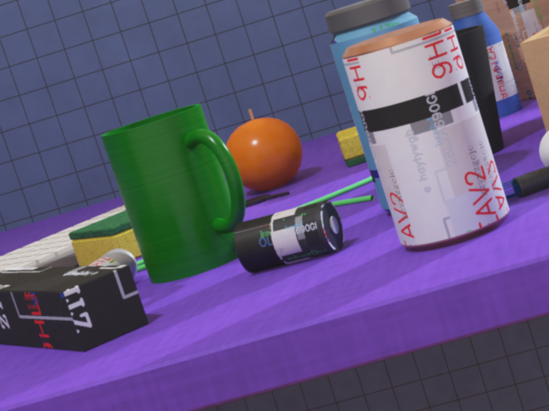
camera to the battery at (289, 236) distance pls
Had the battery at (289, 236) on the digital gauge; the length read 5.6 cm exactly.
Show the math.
True size ≈ 5.6 cm (given)
Edge pixels: (235, 249), (342, 223)
Size in pixels = √((342 - 235)² + (249 - 223)²) = 110 px
Focal length ≈ 1560 px
Distance from the camera = focal length × true size / size in pixels = 1560 × 5.6 / 110 = 79.4 cm
